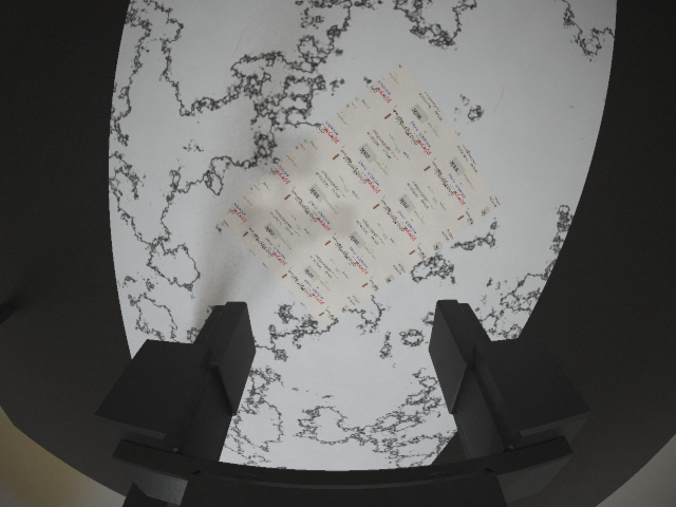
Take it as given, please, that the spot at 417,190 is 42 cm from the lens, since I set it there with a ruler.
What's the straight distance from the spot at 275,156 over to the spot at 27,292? 253.1 cm
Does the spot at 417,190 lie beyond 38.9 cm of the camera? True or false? true
